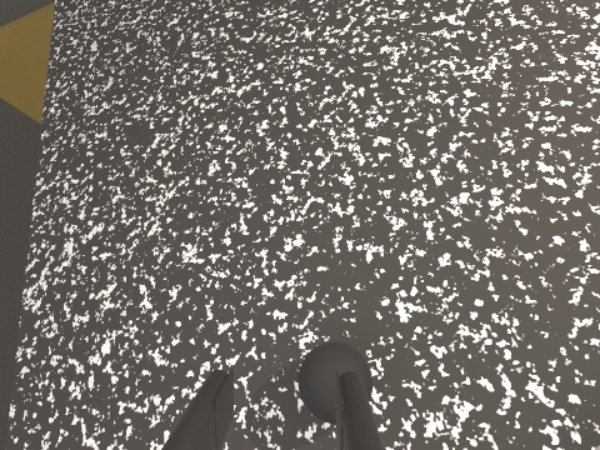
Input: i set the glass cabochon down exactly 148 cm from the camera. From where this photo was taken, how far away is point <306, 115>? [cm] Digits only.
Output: 38.9
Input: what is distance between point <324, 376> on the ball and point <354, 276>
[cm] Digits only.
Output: 10.1
